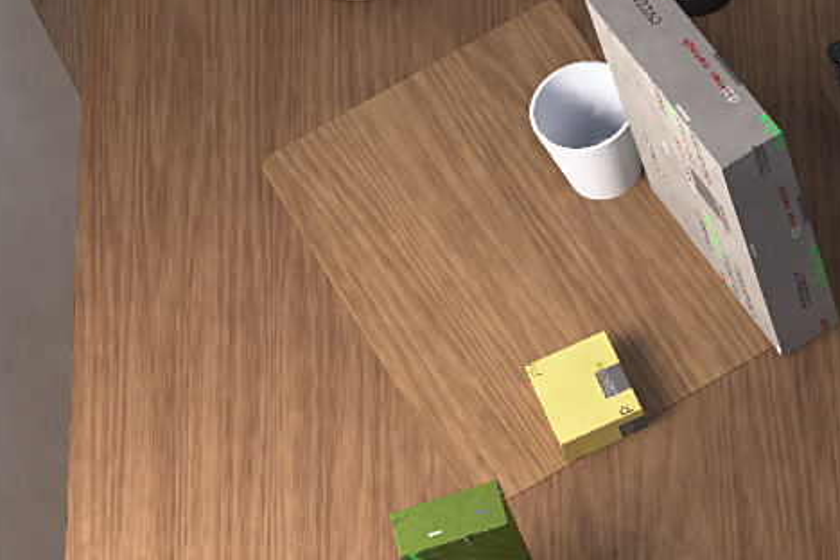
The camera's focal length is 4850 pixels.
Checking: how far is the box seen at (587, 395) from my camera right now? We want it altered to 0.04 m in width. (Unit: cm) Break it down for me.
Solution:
Real size ≈ 6.9 cm
Edges: (548, 414), (626, 378)
Size in pixels = sqrt((626 - 548)^2 + (414 - 378)^2) = 86 px
Depth = focal length * real size / size in pixels = 4850 * 6.9 / 86 = 389.1 cm
